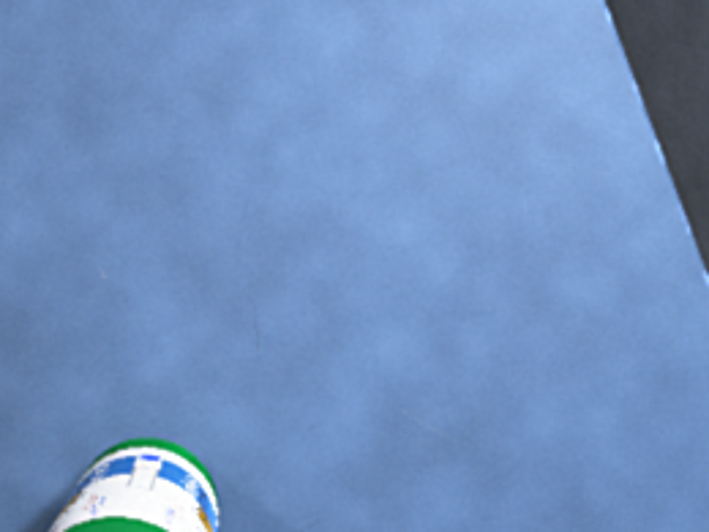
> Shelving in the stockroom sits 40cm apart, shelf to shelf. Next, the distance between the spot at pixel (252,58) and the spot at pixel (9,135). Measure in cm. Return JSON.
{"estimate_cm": 7.9}
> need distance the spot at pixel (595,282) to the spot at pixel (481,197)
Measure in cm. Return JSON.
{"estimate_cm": 4.8}
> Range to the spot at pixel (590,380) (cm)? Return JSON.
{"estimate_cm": 29.1}
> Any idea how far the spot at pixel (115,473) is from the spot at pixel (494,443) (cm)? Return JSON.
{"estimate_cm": 13}
